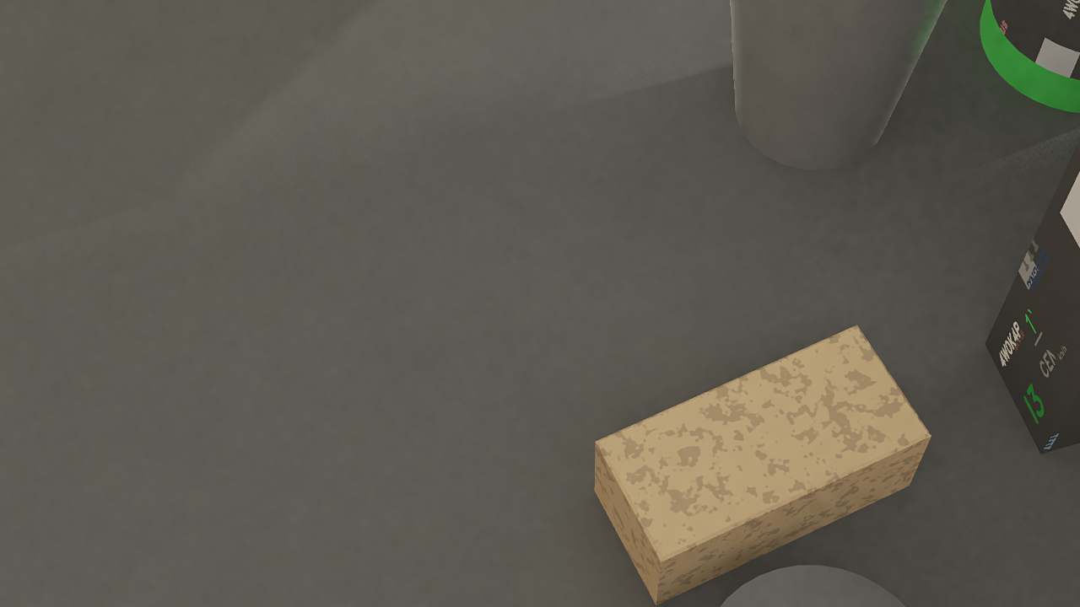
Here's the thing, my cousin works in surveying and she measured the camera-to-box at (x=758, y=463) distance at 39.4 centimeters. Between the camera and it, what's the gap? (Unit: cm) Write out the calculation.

Depth ≈ 39.4 cm, as given
There's nothing to calculate: the depth is 39.4 cm.
